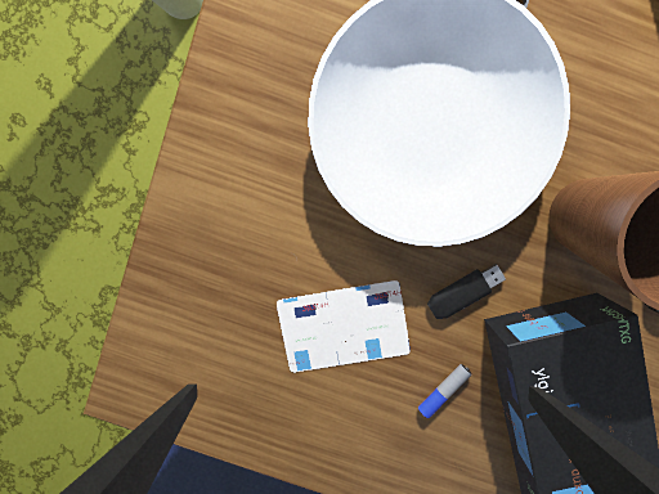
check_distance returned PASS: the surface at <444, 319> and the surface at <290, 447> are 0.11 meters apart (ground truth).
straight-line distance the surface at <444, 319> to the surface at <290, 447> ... 0.11 meters
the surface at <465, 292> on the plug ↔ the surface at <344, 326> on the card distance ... 0.064 meters
